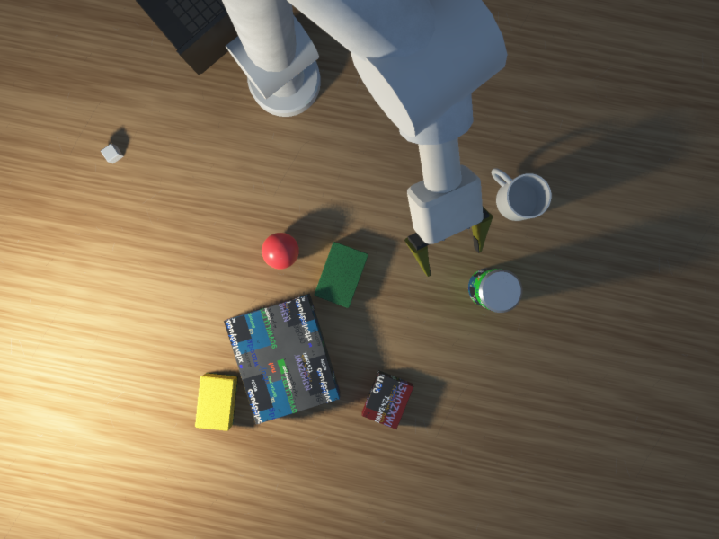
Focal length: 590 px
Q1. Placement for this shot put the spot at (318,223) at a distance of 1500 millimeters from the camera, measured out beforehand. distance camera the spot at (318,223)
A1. It's 1500 millimeters.

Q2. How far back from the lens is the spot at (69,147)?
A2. 1494 millimeters from the camera.

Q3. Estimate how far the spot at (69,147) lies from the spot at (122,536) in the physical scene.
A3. 1012 millimeters

